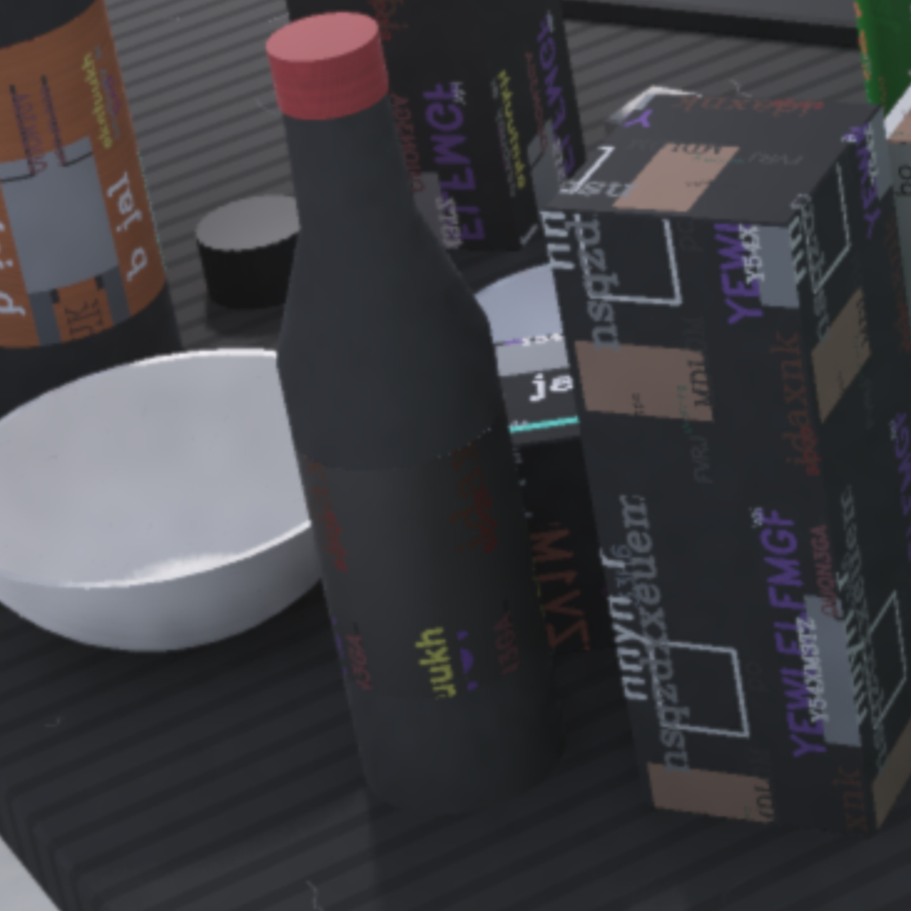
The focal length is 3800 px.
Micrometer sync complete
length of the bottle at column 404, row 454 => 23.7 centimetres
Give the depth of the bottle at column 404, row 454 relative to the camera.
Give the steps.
Actual span ≈ 23.7 cm (given)
Edge pixels: (317, 15), (476, 811)
Span in the image = √((476 − 317)² + (811 − 15)²) = 812 px
Depth = focal length × actual span / span in the image = 3800 × 23.7 / 812 = 110.9 cm
